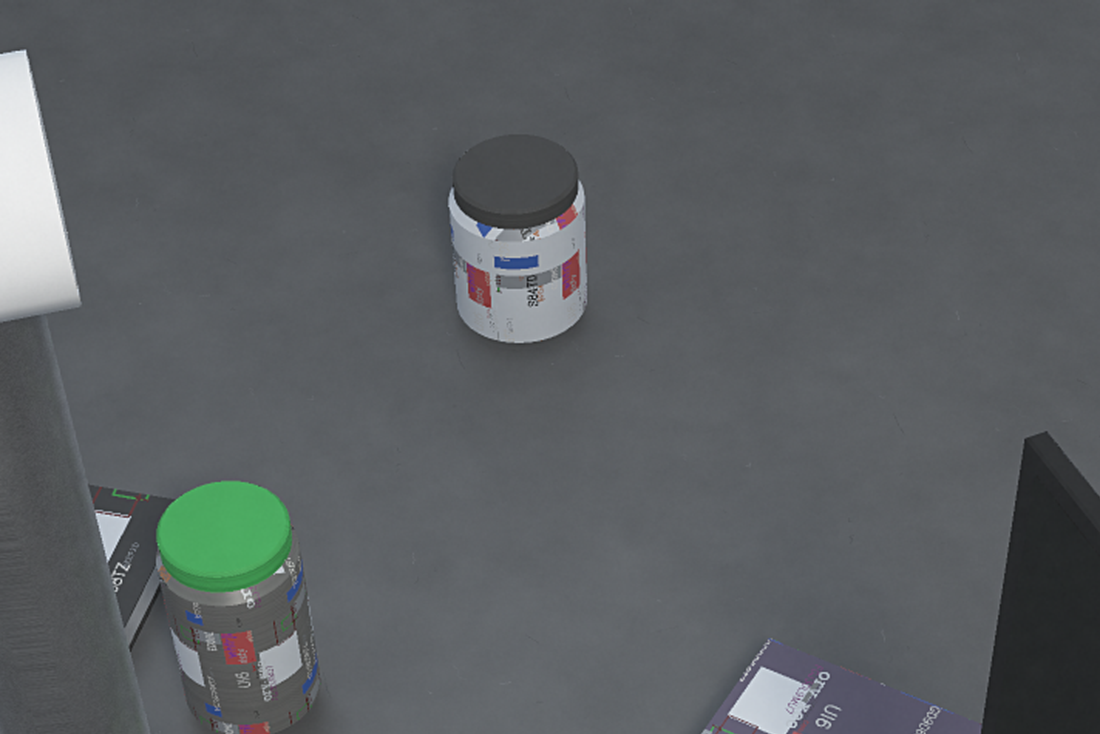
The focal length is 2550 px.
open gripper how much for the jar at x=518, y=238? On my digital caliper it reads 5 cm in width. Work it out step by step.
Physical size = 5.0 cm (from the question)
So the width is 5.0 cm.
